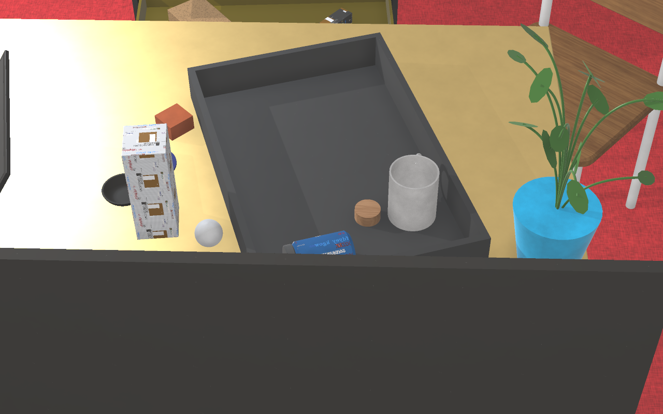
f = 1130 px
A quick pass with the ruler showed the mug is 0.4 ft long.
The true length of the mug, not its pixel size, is 0.4 ft.
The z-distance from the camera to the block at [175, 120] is 6.5 ft.
